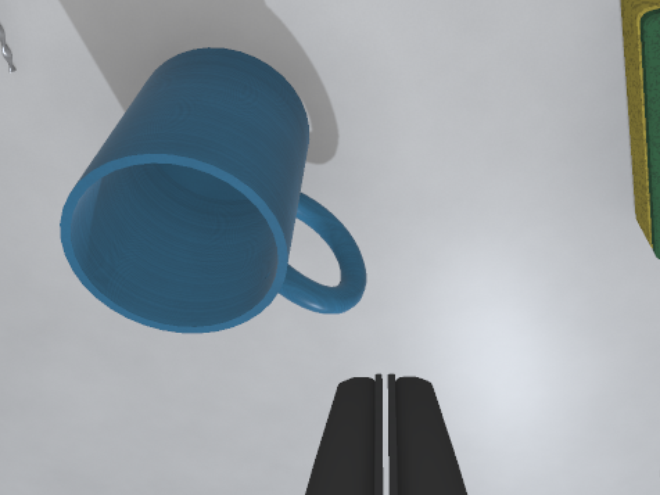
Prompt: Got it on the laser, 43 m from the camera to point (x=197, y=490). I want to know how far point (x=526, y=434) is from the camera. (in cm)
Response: 38.2 centimetres

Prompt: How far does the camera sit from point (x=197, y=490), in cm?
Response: About 42.6 centimetres, going by the photo. Is 43 m a typo?

